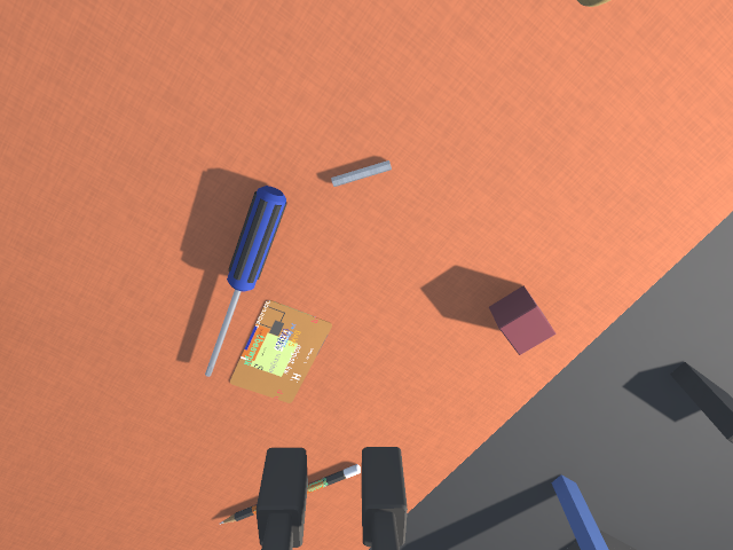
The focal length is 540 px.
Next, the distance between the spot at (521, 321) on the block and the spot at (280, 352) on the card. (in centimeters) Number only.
18
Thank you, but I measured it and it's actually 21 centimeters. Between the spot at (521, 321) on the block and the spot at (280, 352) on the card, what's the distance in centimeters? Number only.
21
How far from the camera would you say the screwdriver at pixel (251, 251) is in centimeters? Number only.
41
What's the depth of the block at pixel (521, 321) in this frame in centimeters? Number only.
43
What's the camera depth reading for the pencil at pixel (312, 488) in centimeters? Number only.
55
